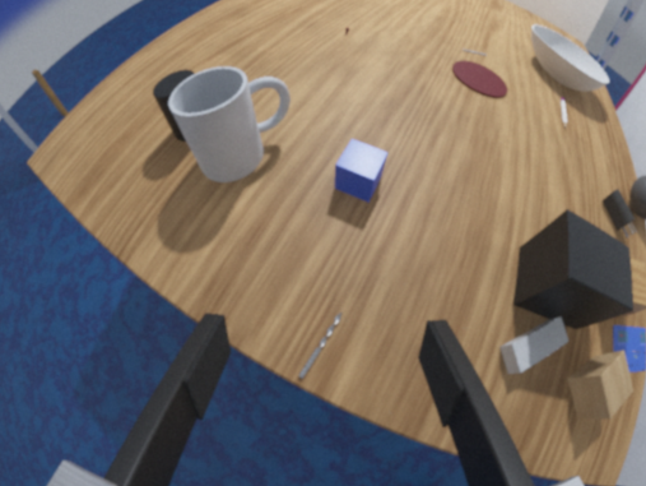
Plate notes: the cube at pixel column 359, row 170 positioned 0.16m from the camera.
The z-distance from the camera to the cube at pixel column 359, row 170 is 0.16m.
